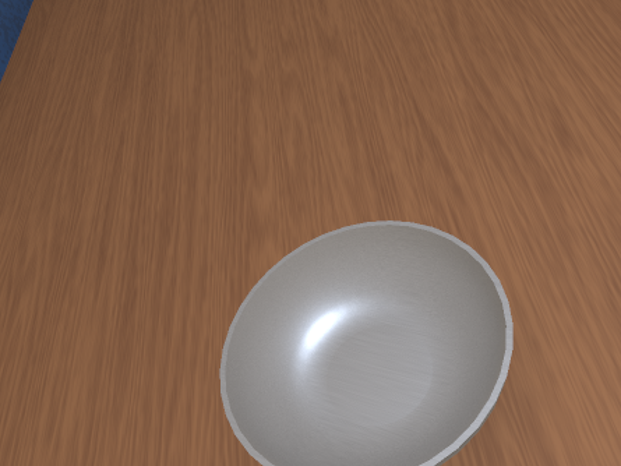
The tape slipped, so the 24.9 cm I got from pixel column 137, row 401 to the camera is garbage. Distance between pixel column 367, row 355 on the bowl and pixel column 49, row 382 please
It's about 21.6 cm.
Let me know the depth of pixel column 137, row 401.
Roughly 39.4 cm from the viewpoint.
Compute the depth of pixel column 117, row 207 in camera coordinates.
Roughly 52.5 cm.
